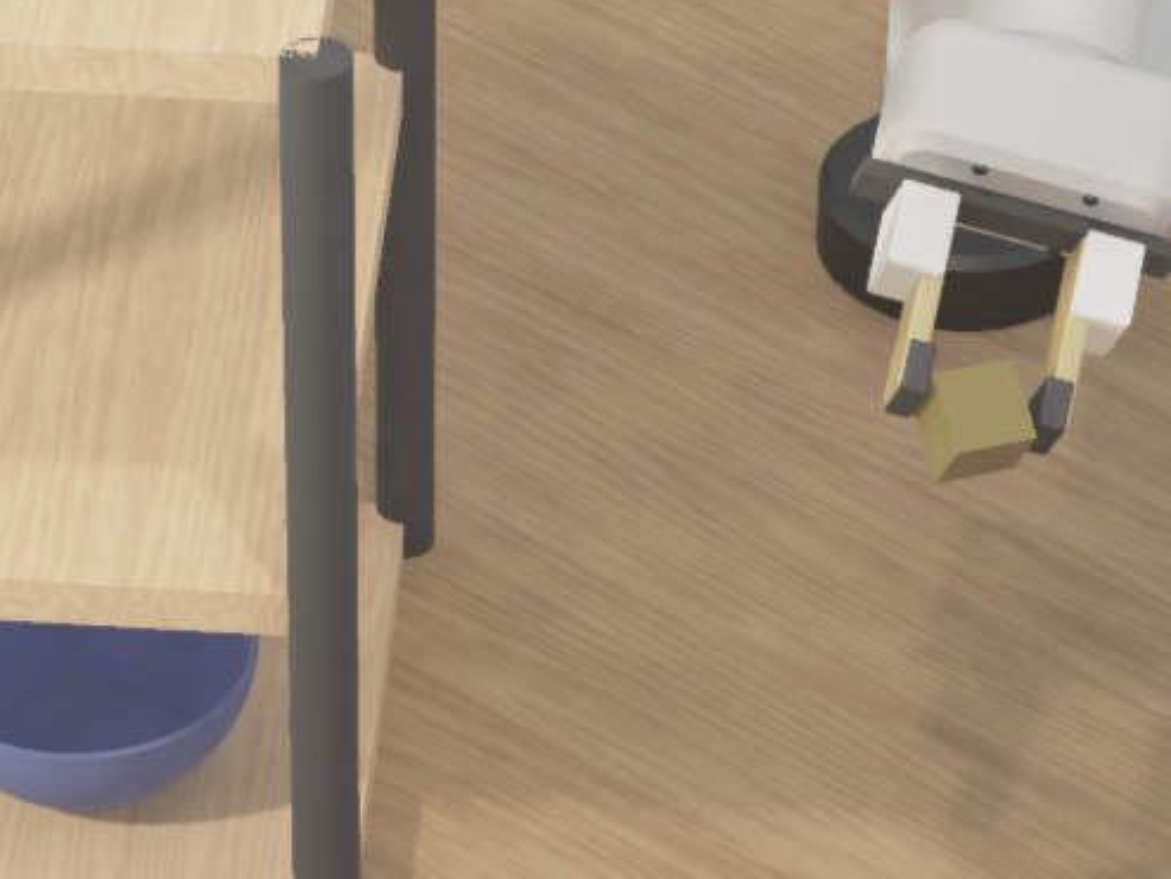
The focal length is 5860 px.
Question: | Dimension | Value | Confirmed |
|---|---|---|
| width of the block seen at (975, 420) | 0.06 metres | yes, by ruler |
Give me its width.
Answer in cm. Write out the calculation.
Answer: True size = 6.0 cm (as stated)
Answer: 6.0 cm
